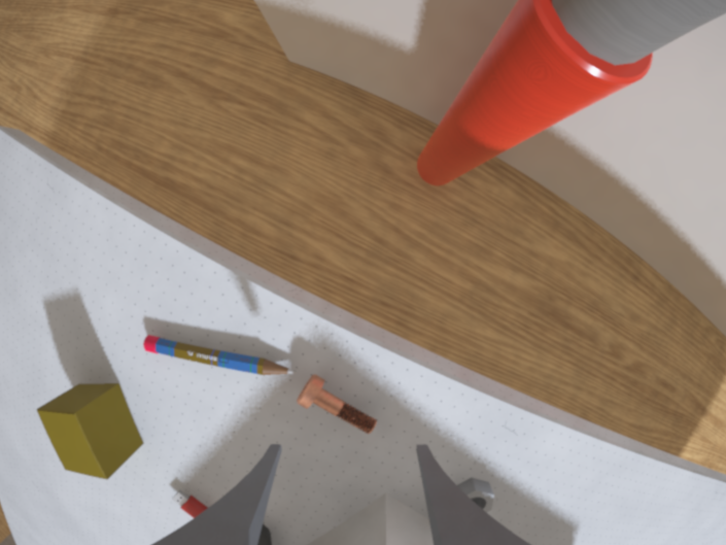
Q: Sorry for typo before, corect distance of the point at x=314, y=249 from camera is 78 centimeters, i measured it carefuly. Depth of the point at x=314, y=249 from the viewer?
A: 78 centimeters
